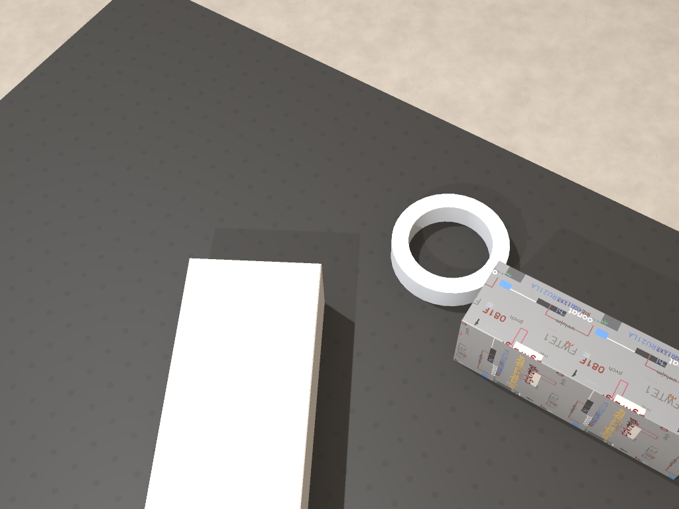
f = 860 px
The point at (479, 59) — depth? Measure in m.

2.024 m

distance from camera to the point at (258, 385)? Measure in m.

0.663 m

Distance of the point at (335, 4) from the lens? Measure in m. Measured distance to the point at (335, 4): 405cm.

4.05 m

